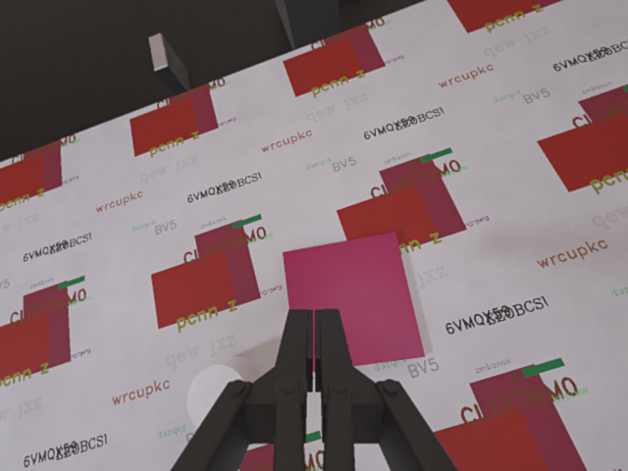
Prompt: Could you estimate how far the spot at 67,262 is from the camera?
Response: 264 millimeters

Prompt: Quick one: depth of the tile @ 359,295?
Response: 213 millimeters

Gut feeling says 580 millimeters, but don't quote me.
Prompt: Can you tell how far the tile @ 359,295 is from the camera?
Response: 213 millimeters

